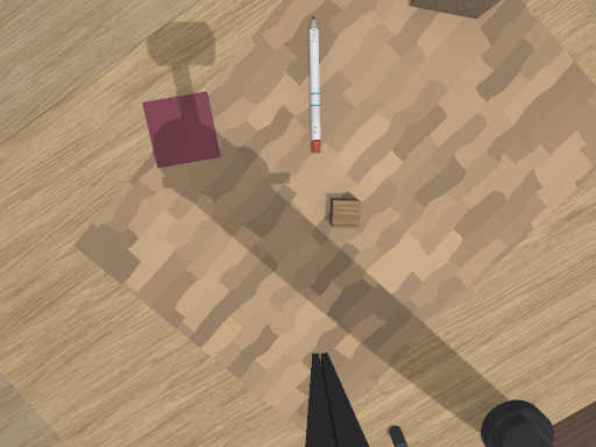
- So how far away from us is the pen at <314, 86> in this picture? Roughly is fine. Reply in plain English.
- The pen at <314, 86> sits about 39 cm away.
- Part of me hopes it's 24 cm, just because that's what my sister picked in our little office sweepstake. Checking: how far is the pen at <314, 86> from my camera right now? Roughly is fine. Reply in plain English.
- It's about 39 cm away.
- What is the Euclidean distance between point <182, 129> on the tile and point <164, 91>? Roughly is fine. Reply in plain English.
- My estimate is 5 cm.
